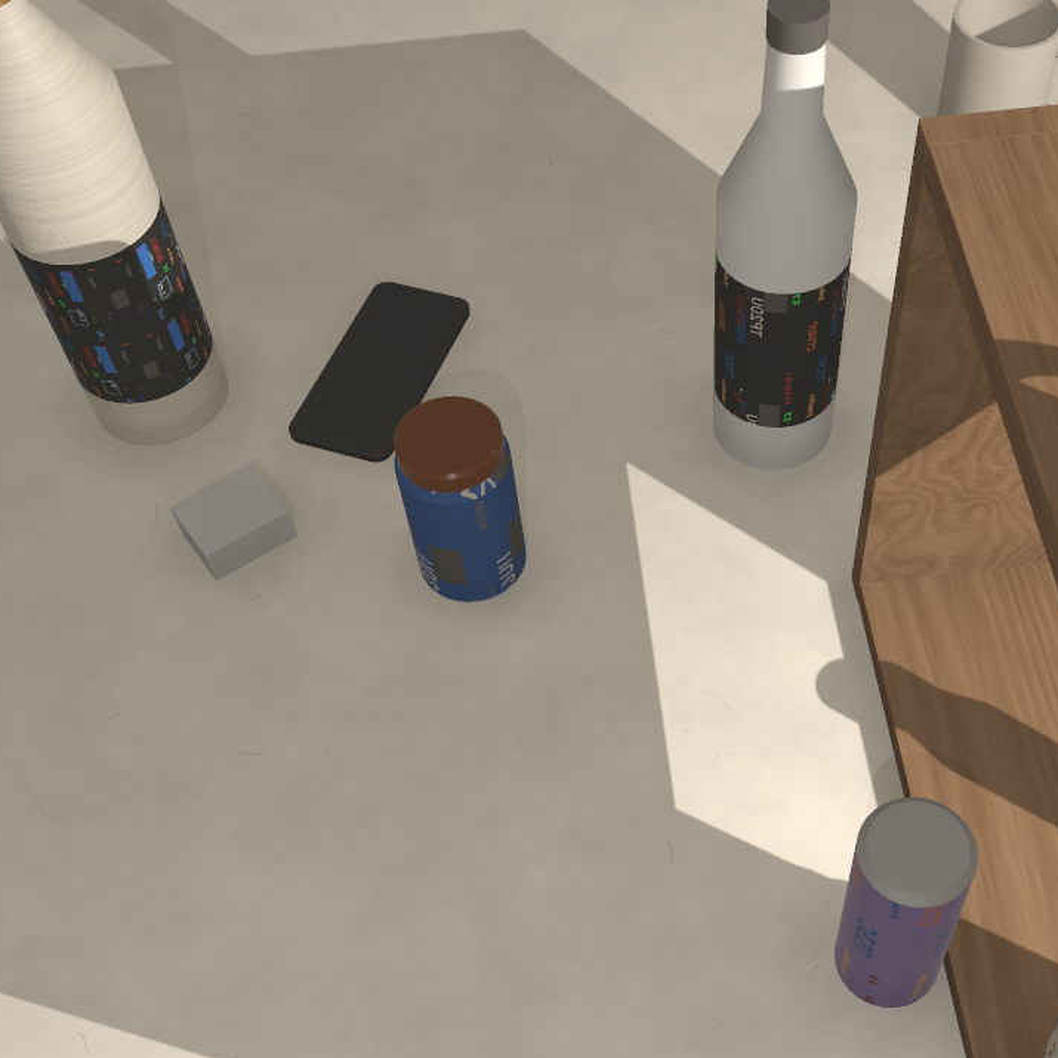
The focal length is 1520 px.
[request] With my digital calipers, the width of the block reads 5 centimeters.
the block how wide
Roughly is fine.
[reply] Based on your figure, 5 centimeters.
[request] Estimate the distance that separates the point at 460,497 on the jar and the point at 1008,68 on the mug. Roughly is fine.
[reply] It comes to 45 centimeters.
